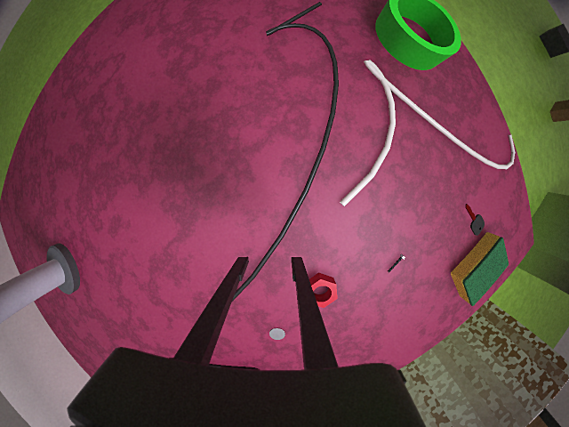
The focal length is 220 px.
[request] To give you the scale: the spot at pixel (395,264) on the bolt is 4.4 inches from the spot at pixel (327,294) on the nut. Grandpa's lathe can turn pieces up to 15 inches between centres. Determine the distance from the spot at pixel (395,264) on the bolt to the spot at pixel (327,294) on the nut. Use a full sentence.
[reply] Measured point to point, the spot at pixel (395,264) on the bolt and the spot at pixel (327,294) on the nut are 4.4 inches apart.
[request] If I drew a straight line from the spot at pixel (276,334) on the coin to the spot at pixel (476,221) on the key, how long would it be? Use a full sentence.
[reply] The segment joining the spot at pixel (276,334) on the coin and the spot at pixel (476,221) on the key has a length of 15.5 inches.
